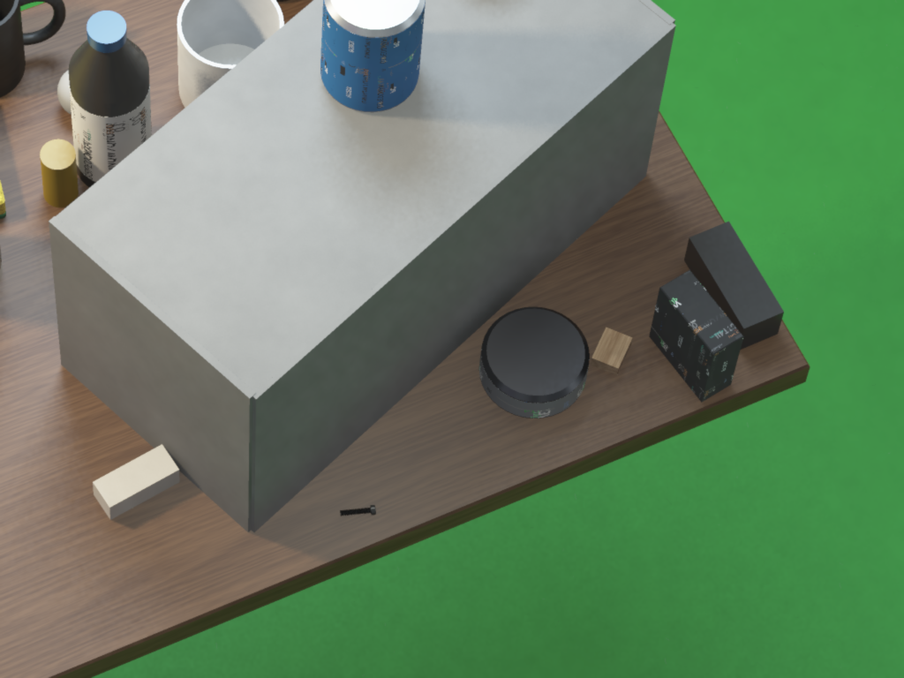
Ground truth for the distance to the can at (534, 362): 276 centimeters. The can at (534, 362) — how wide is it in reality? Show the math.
Depth = 276.0 cm, as given
Edge pixels: (480, 355), (587, 369)
Size in the image = sqrt((587 - 480)**2 + (369 - 355)**2) = 108 px
Focal length ~ 3580 px
True size = depth * size in the image / focal length = 276.0 * 108 / 3580 = 8.3 cm
